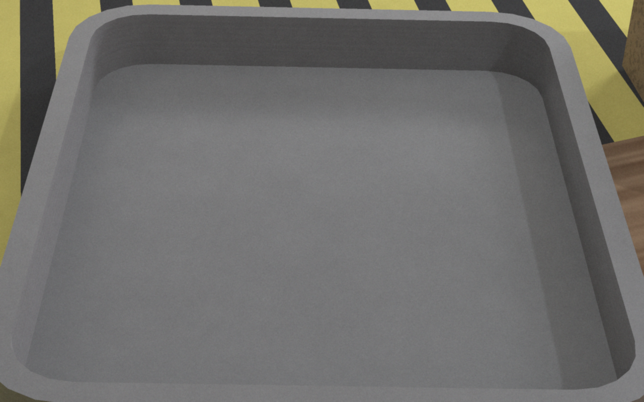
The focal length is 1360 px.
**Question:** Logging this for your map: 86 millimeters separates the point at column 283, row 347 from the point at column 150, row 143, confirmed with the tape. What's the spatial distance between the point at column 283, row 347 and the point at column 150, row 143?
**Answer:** 86 millimeters

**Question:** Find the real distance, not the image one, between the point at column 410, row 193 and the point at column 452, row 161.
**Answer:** Around 19 millimeters

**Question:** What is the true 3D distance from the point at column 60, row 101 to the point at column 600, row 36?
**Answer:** Around 168 millimeters

